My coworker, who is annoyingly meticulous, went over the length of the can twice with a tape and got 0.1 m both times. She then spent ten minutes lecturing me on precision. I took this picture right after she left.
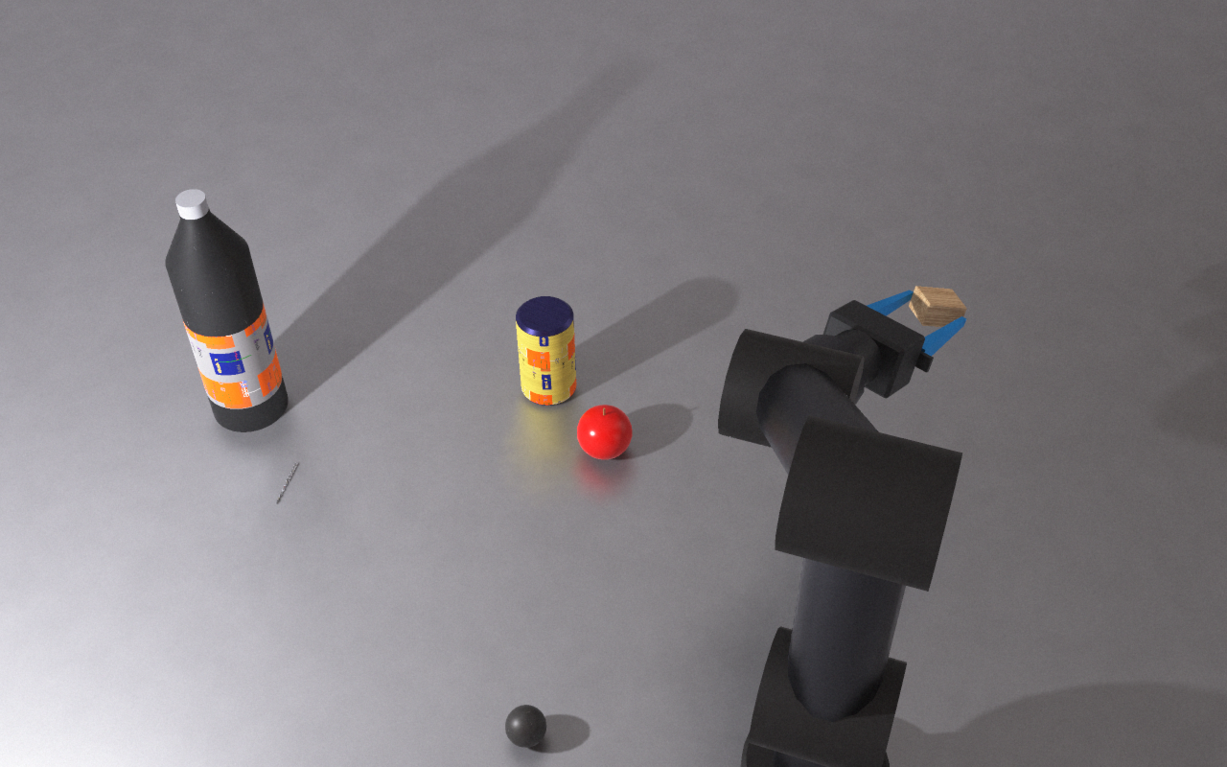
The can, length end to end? 0.1 m.
